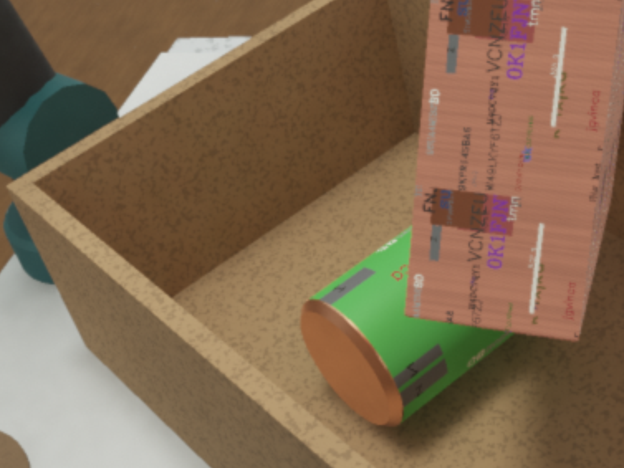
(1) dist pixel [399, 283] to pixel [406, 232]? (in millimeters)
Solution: 41
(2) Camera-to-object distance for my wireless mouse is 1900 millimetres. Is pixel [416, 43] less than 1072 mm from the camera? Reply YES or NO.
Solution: YES
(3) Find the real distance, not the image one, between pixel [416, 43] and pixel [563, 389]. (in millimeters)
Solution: 237
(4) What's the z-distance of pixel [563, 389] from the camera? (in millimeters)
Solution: 587
